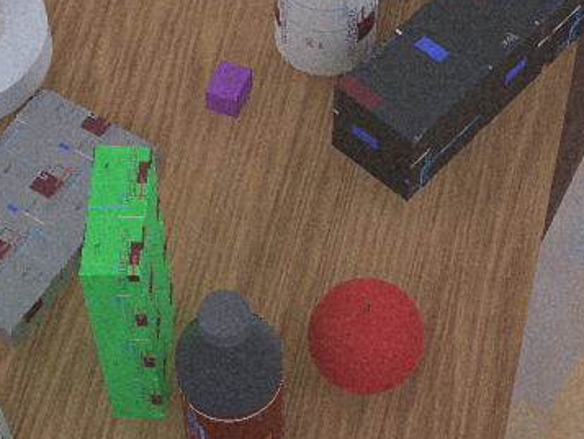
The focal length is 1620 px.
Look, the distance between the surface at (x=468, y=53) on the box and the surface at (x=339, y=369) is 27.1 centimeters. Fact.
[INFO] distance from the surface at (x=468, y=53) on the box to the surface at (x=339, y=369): 27.1 centimeters
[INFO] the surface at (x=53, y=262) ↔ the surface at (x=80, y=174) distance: 7.9 centimeters
